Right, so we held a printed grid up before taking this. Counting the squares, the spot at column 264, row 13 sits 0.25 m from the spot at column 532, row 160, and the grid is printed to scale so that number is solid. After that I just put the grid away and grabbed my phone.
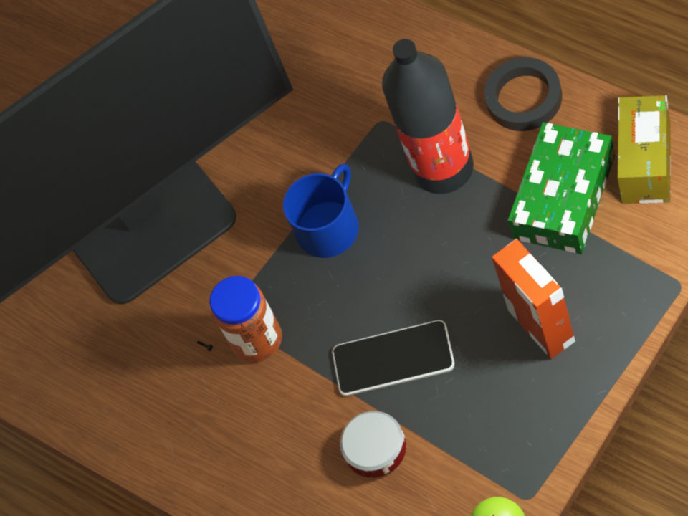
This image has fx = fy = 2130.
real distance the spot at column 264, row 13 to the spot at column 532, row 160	0.25 m
